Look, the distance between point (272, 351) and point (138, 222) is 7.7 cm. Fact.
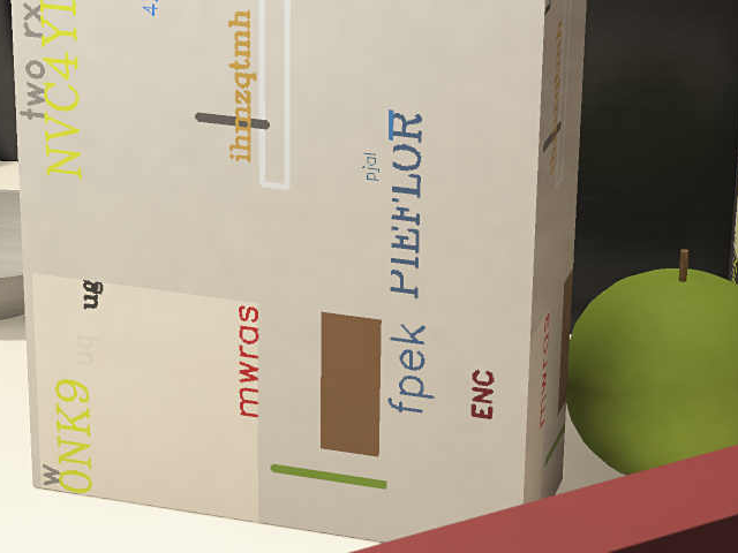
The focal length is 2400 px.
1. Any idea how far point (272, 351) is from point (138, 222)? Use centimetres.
7.7 cm.
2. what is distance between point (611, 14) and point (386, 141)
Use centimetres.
24.7 cm.
